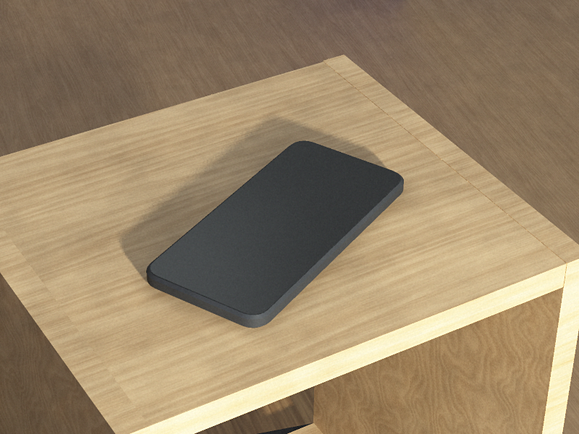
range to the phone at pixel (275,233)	31 inches
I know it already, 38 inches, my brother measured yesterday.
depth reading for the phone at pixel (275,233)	38 inches
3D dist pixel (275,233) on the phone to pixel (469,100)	101 inches
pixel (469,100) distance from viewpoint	137 inches
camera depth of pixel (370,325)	36 inches
